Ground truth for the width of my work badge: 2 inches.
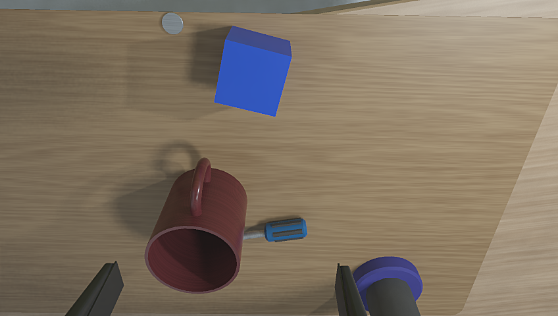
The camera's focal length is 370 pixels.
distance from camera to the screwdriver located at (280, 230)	16 inches
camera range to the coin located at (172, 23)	12 inches
